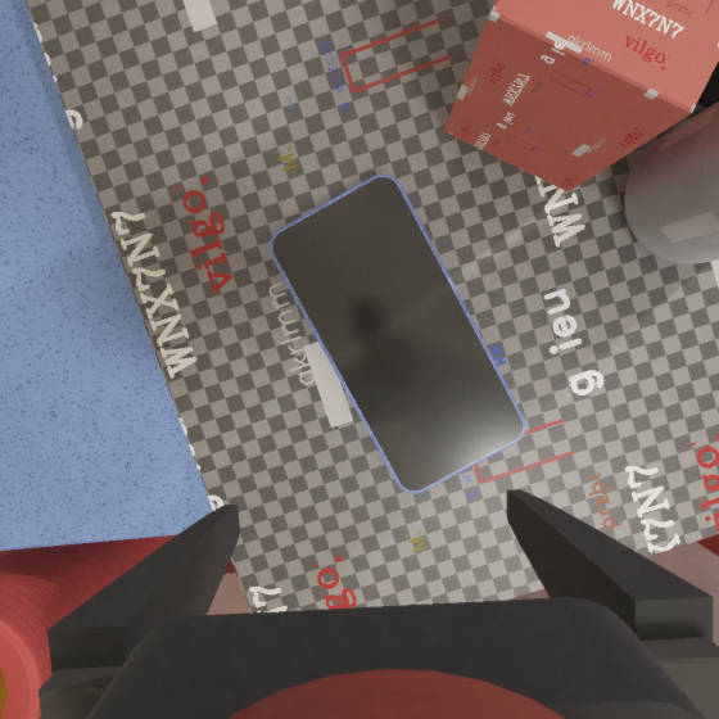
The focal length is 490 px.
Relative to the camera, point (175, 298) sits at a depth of 25.8 centimetres.
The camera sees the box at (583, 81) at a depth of 16.4 centimetres.
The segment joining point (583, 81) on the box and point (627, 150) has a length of 4.1 centimetres.
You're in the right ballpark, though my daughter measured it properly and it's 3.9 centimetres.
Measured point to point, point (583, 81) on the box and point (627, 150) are 3.9 centimetres apart.
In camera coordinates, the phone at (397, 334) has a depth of 23.5 centimetres.
